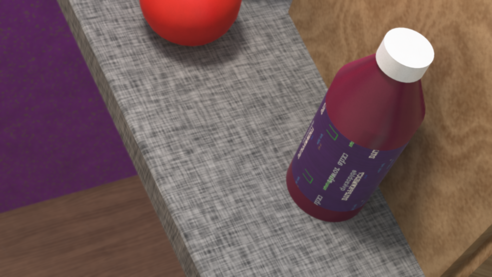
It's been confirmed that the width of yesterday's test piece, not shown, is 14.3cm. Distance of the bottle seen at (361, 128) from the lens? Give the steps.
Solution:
Physical span ≈ 5.8 cm
Edges: (324, 97), (402, 150)
Span in pixels = sqrt((402 - 324)^2 + (150 - 97)^2) = 94 px
Focal length ≈ 790 px
Depth = focal length * physical span / span in pixels = 790 * 5.8 / 94 = 48.7 cm
